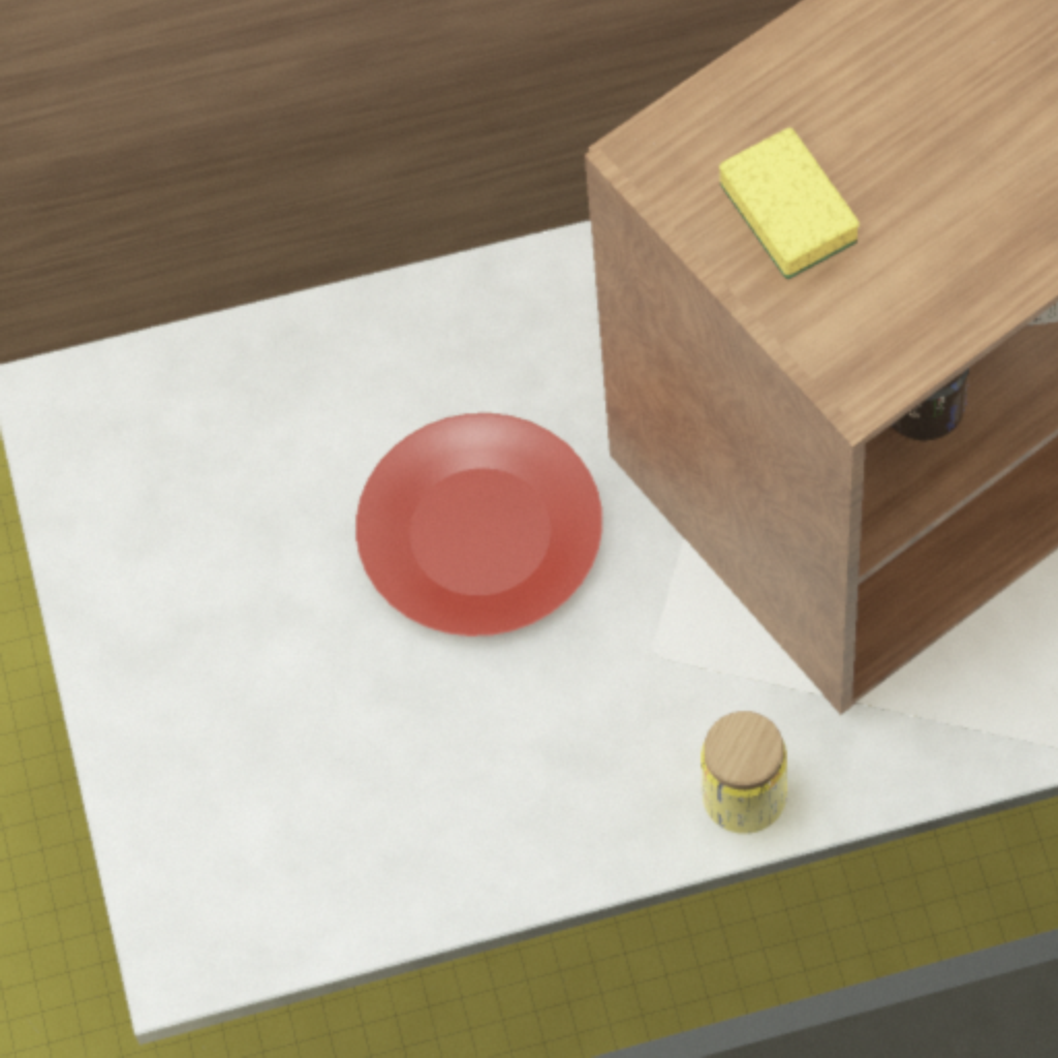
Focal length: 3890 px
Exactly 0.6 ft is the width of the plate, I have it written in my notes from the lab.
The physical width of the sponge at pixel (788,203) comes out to 0.2 ft.
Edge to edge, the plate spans 0.6 ft.
